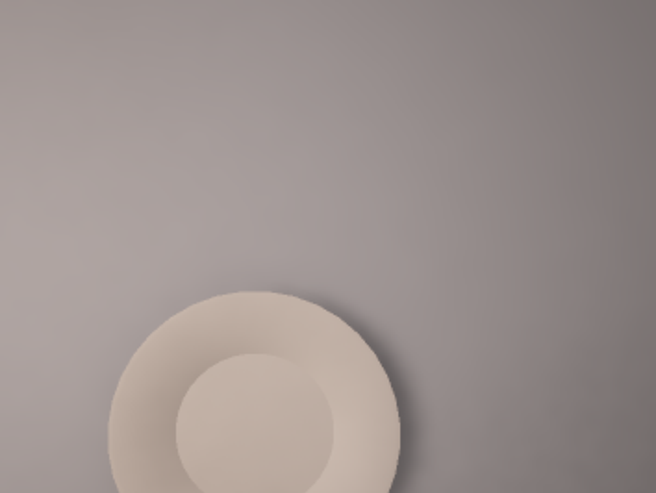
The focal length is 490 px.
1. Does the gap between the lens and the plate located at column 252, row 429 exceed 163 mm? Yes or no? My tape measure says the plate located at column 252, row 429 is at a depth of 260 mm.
Yes
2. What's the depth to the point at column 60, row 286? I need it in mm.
259 mm
